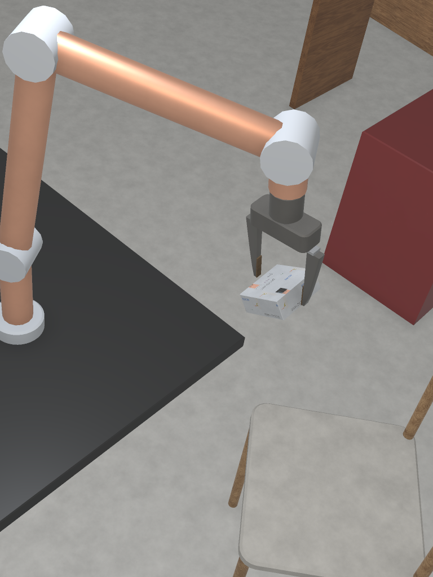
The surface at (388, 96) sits 161 inches from the camera.
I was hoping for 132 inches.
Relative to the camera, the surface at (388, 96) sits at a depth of 161 inches.
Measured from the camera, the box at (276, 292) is 50 inches away.
